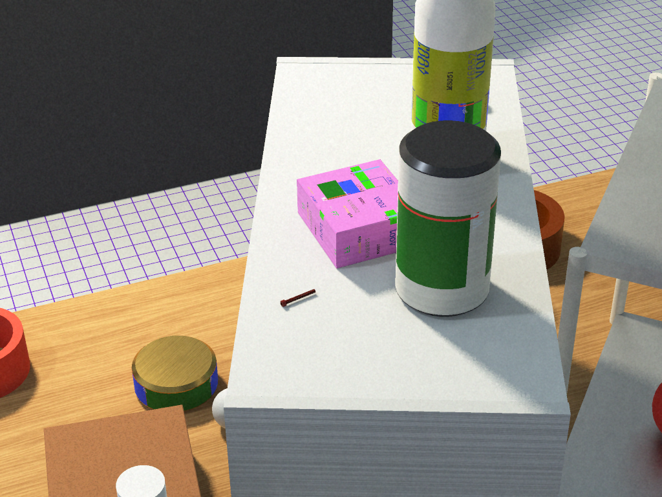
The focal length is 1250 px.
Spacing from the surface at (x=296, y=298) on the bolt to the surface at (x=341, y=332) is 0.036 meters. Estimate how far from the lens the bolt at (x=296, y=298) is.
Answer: about 0.679 meters
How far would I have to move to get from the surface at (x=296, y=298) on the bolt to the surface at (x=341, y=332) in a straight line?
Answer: 0.036 meters
